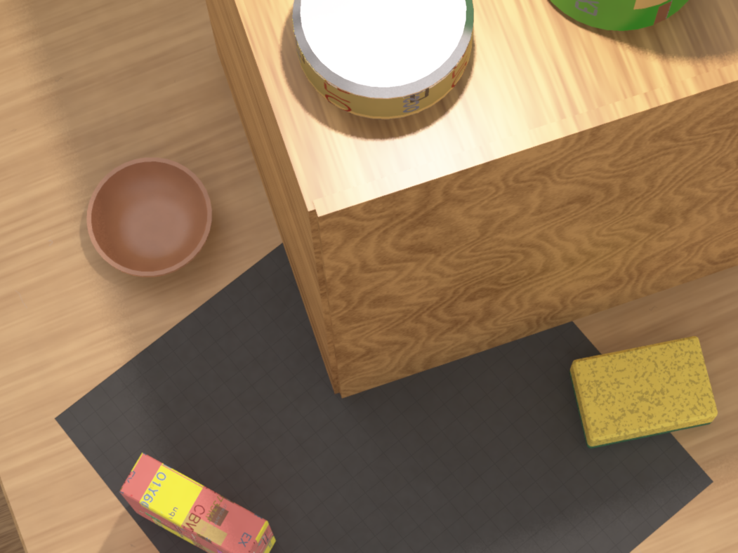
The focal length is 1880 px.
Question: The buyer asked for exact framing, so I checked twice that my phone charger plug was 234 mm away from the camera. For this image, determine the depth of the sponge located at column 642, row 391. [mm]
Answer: 1219 mm, roughly.

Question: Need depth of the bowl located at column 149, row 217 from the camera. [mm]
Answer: Depth: 1283 mm.

